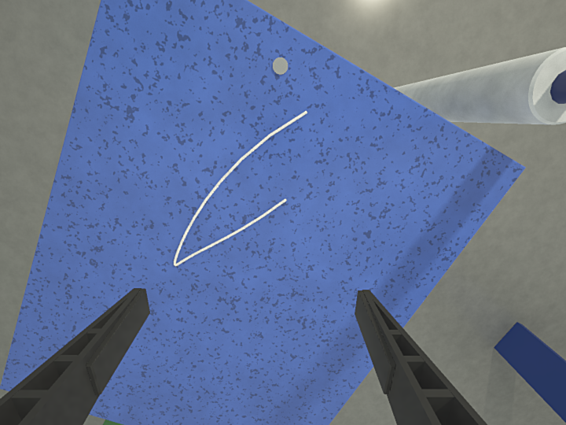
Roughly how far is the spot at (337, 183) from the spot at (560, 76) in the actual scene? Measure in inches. 11.4 inches
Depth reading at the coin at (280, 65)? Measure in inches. 13.6 inches
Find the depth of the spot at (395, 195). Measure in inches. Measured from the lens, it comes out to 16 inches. 16 inches
